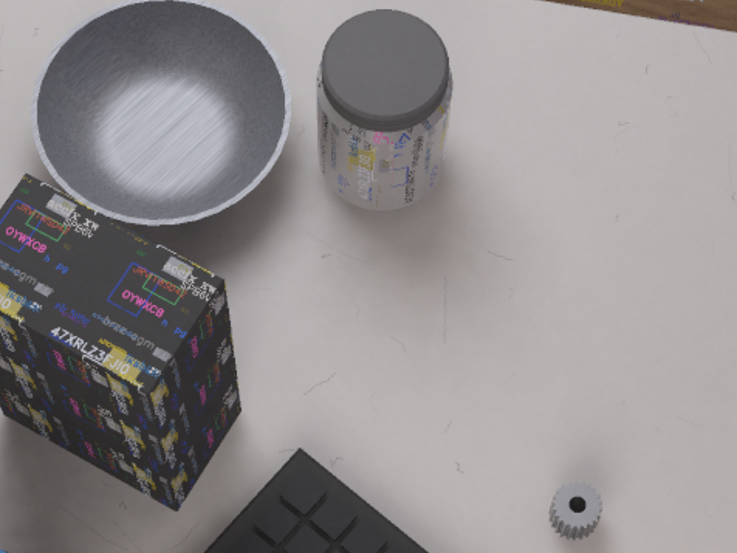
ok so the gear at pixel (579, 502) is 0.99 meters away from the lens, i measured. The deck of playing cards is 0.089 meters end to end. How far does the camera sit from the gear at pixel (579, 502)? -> The answer is 0.99 meters.
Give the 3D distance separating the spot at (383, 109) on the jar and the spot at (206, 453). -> I get 0.185 meters.
